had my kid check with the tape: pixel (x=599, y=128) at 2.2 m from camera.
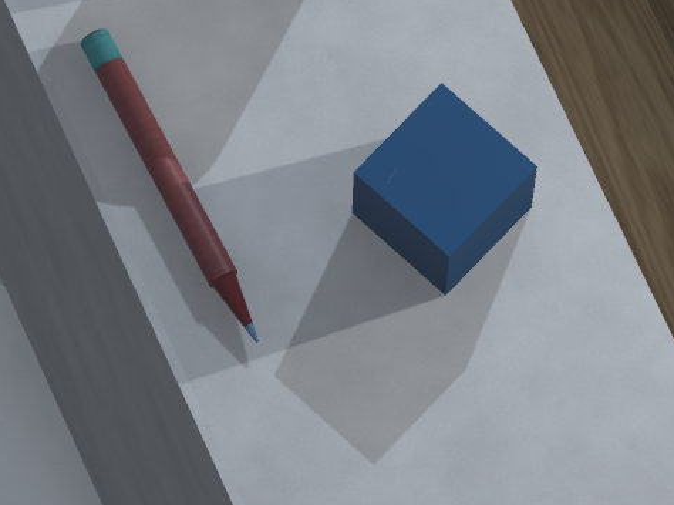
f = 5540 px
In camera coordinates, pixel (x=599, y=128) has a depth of 2.2 m.
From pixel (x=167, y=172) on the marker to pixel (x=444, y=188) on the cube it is 0.11 m.
